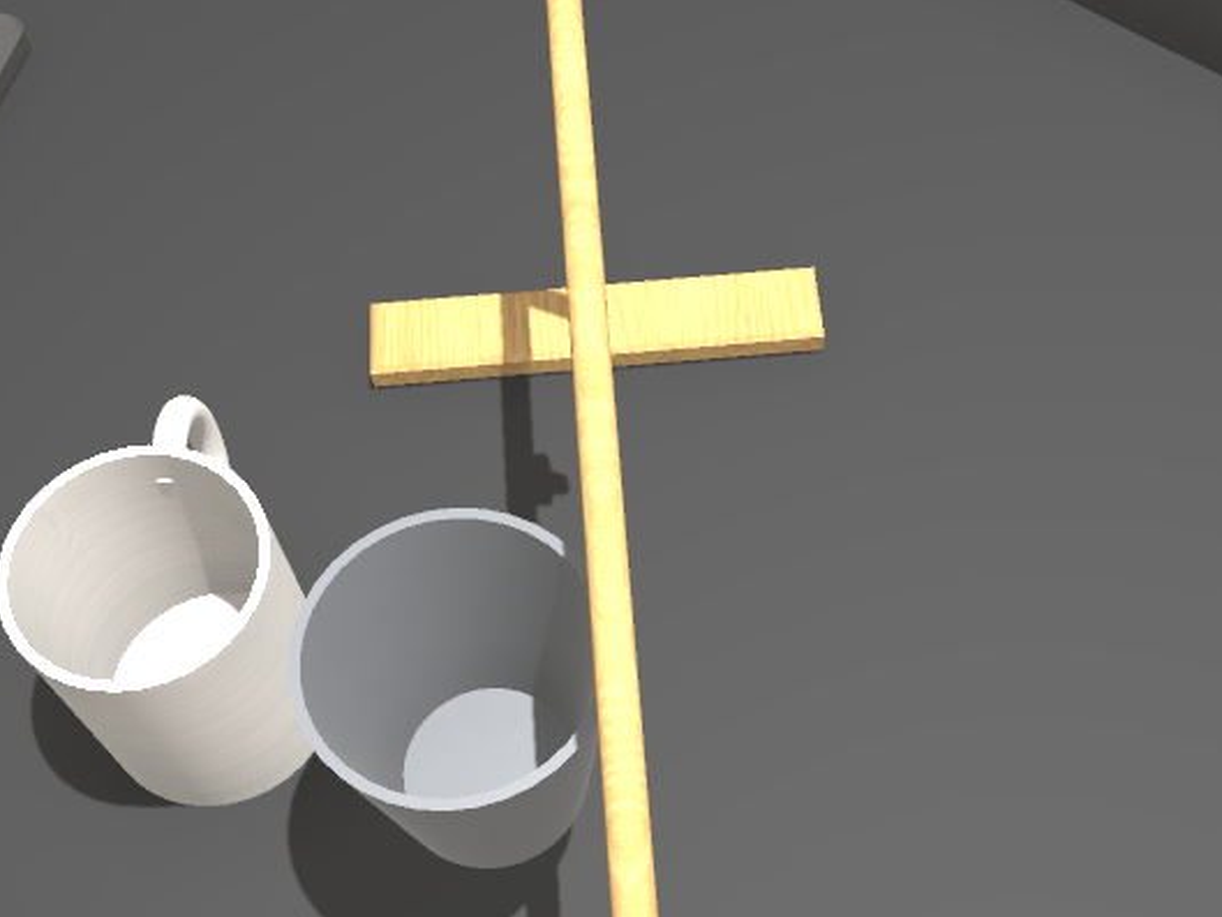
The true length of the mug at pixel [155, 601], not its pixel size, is 11.7 cm.
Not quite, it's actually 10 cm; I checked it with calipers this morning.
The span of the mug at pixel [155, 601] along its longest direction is 10 cm.
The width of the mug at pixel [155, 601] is 6 cm.
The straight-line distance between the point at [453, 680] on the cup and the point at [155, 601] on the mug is 10.4 cm.
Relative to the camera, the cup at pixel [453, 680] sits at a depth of 42.7 cm.
